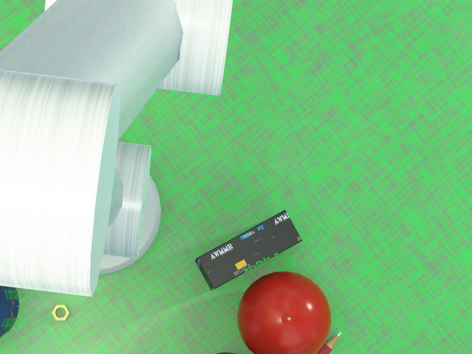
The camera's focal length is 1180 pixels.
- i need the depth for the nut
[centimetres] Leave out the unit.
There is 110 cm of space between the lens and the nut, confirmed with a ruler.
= 110
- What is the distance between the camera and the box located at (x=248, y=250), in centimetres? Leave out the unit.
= 103.8
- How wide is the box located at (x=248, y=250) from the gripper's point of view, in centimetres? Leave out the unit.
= 3.1
